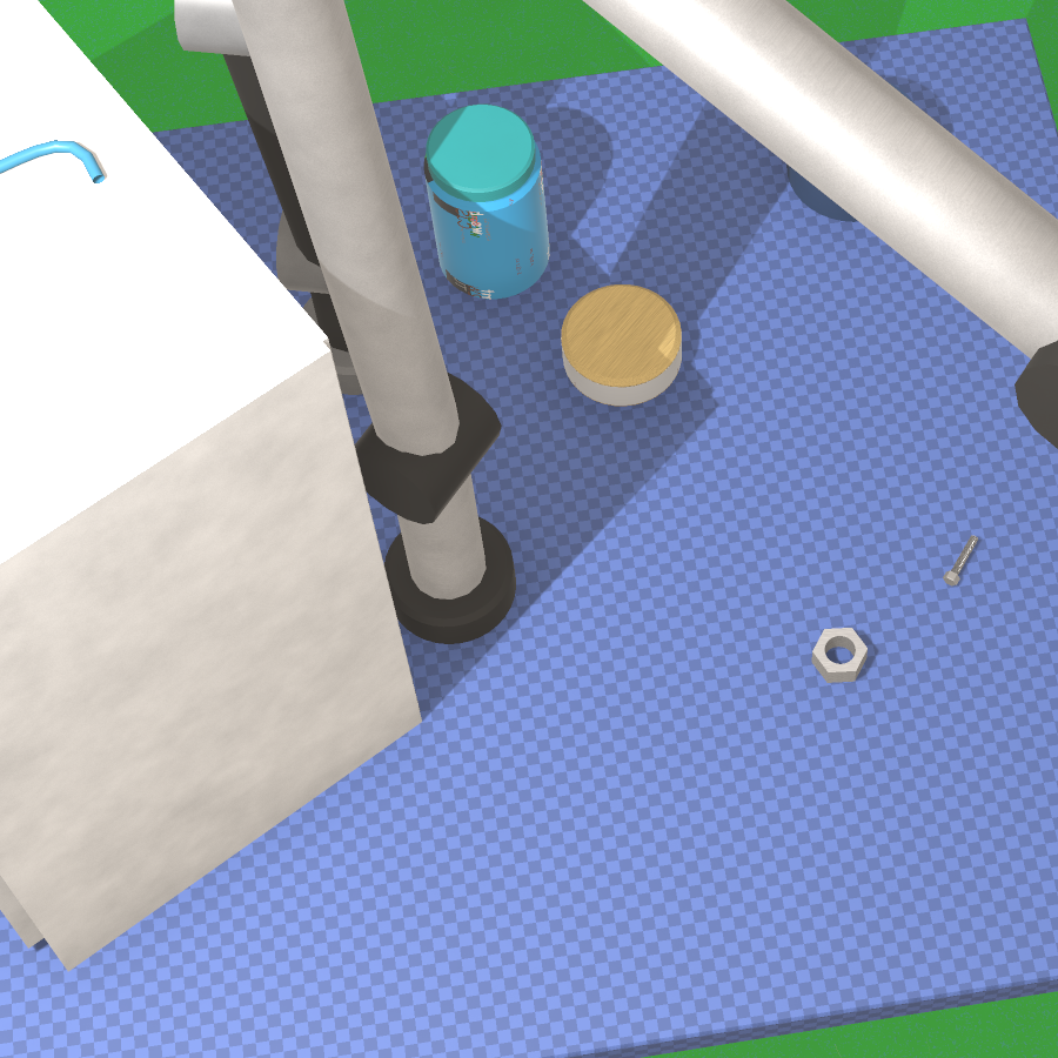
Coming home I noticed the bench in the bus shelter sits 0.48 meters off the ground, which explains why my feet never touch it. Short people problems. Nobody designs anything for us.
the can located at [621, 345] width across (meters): 0.08
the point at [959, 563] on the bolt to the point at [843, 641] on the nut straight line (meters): 0.1
